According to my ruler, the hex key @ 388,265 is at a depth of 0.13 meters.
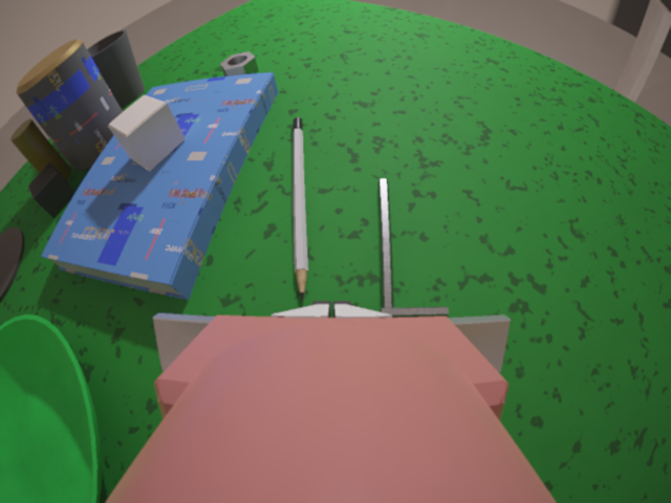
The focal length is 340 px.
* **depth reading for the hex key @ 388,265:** 0.13 meters
